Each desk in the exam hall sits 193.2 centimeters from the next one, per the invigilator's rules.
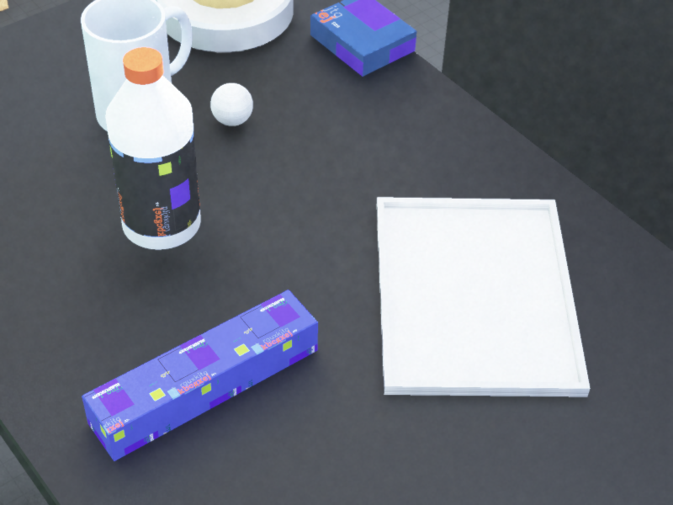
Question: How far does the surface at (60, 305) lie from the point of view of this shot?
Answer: roughly 97.4 centimeters

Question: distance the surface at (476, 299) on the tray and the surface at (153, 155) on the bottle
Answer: roughly 28.9 centimeters

